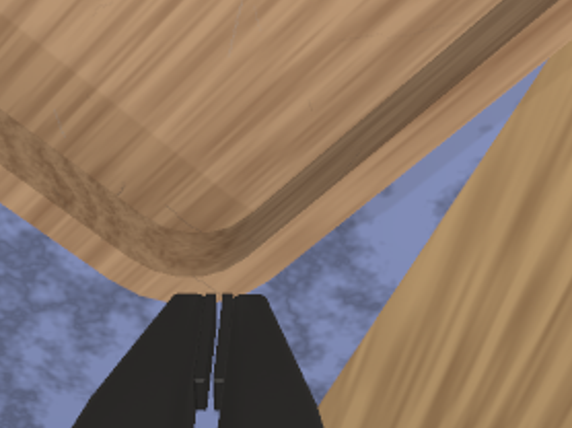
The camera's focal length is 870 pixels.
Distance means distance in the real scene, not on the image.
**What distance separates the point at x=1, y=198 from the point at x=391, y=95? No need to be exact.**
approx. 8 centimetres

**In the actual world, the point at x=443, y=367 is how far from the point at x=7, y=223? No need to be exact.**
approx. 11 centimetres

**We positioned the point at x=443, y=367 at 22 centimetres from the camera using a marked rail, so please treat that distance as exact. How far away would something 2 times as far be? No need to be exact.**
44 centimetres

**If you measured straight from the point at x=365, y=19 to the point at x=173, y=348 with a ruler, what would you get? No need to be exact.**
approx. 8 centimetres

